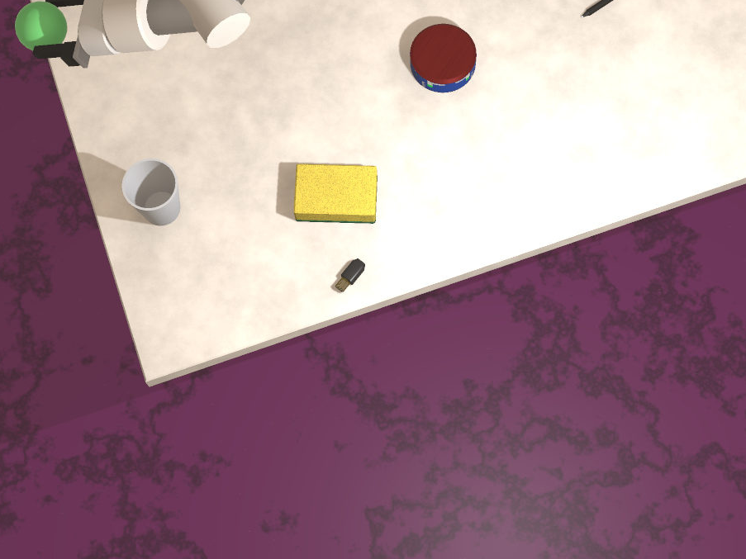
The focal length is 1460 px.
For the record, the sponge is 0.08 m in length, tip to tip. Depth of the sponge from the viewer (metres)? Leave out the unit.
1.44
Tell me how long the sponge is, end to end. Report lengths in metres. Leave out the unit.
0.08
